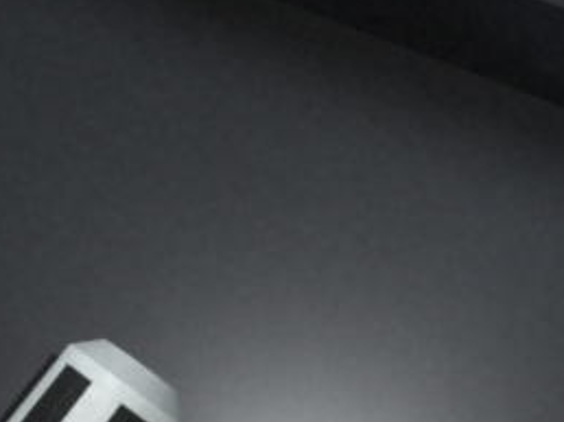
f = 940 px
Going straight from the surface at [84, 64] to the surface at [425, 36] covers 0.055 metres.
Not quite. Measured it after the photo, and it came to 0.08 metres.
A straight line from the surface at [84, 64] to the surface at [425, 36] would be 0.08 metres long.
